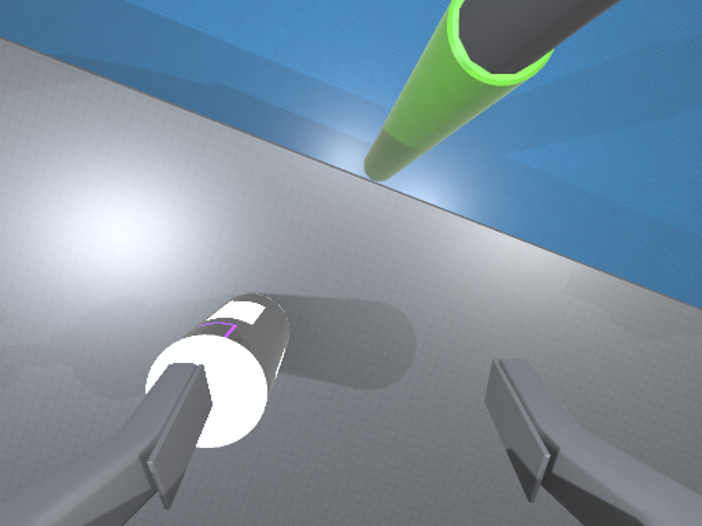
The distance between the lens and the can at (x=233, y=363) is 20 cm.
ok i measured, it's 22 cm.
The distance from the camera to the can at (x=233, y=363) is 22 cm.
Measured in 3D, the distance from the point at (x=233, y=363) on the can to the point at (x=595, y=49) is 141 cm.
